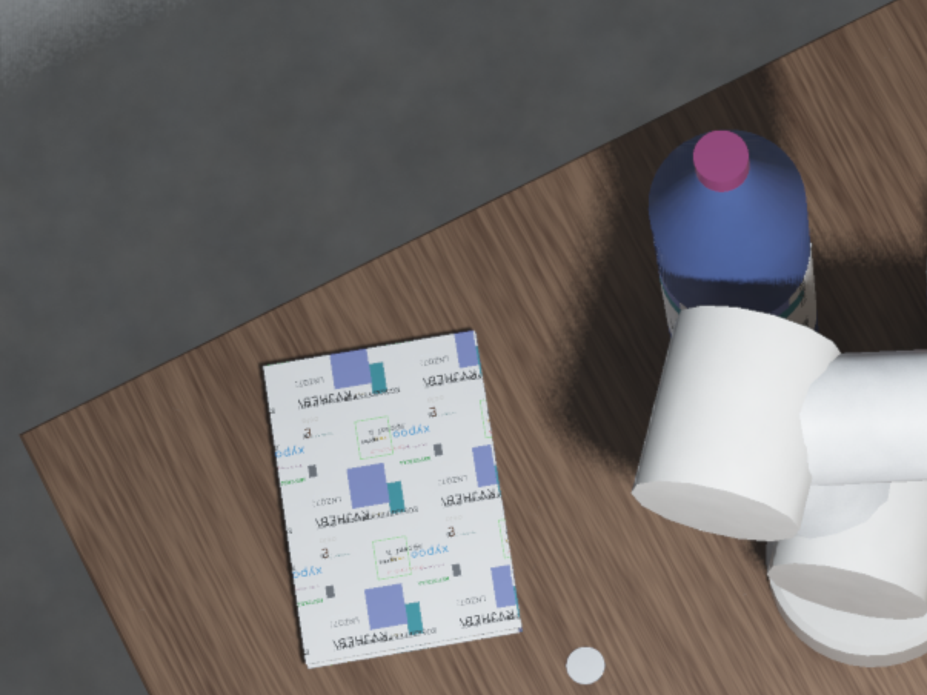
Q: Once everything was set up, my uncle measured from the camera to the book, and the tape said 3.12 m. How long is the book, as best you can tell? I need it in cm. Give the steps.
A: Depth ≈ 312.0 cm (given)
Endpoints: (367, 349), (414, 649)
Apparent size = √((414 - 367)² + (649 - 349)²) = 304 px
Focal length ≈ 5620 px
Real size = depth × apparent size / focal length = 312.0 × 304 / 5620 = 16.9 cm
